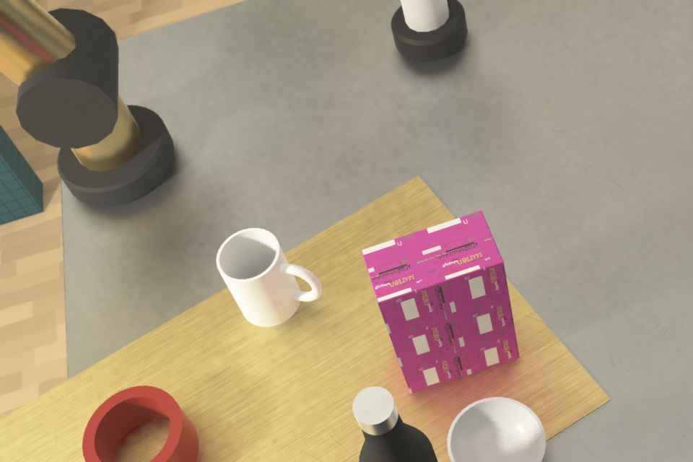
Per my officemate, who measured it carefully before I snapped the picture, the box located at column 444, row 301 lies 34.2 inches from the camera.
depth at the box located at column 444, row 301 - 34.2 inches
